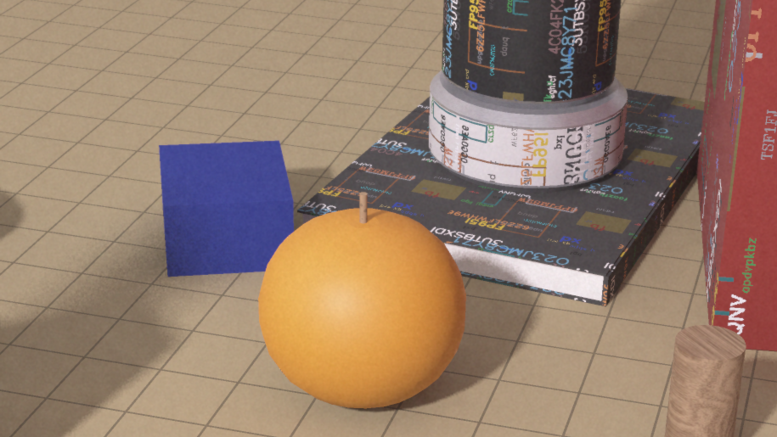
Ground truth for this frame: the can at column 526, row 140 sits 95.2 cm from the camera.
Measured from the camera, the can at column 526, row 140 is 95.2 cm away.
